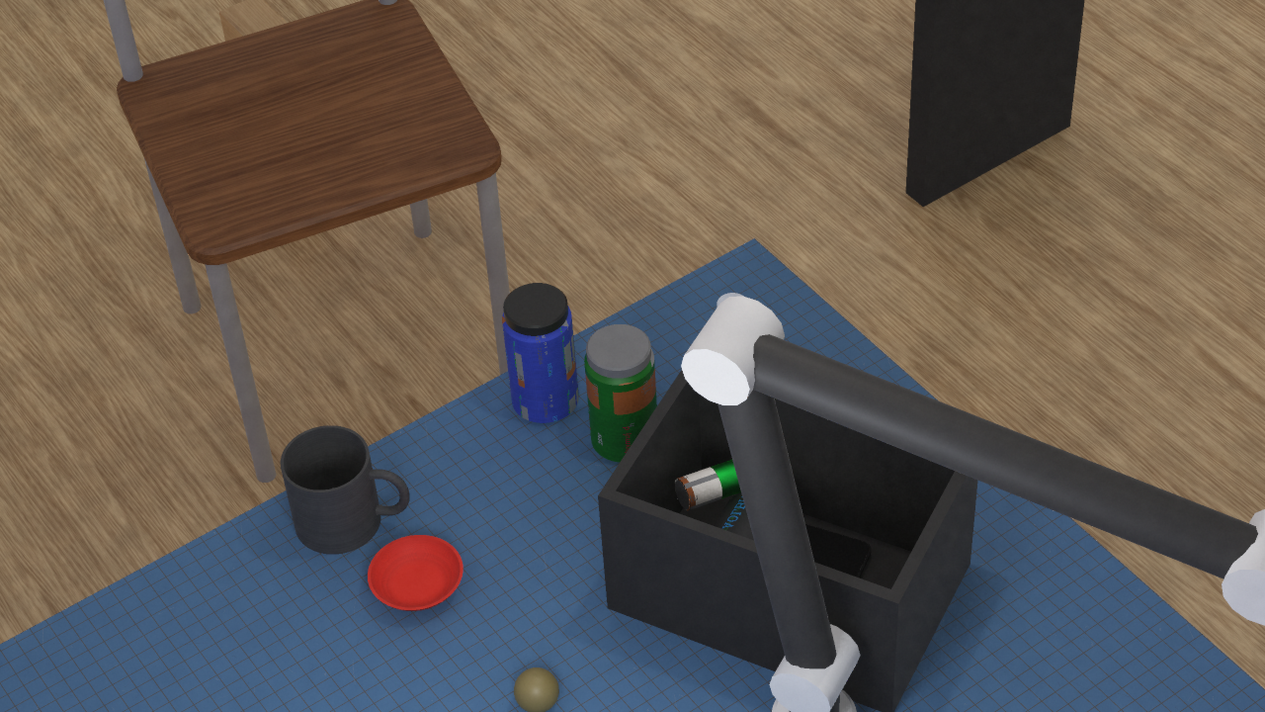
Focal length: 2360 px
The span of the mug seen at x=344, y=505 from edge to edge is 12 centimeters.
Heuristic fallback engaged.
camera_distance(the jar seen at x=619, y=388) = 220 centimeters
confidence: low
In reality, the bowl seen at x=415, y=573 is 9 centimeters wide.
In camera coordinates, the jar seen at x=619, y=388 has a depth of 236 centimeters.
